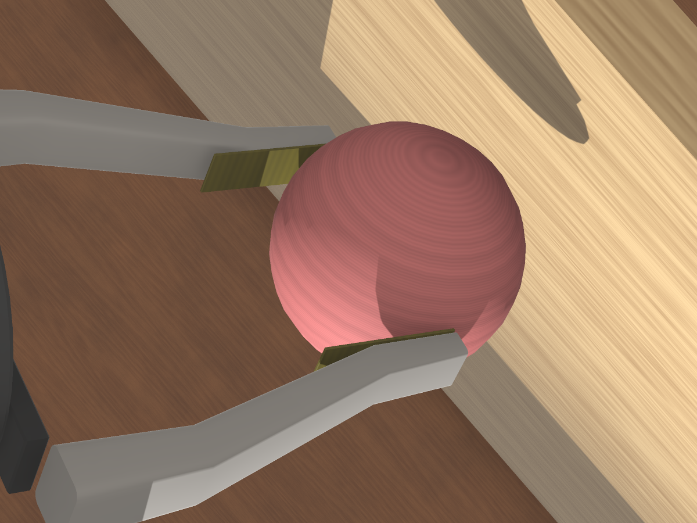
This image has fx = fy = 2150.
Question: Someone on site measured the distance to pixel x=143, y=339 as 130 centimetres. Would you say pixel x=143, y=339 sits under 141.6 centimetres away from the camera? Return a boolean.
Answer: true

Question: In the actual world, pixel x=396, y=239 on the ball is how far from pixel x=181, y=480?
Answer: around 6.7 centimetres

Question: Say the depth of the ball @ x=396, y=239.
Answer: around 39.6 centimetres

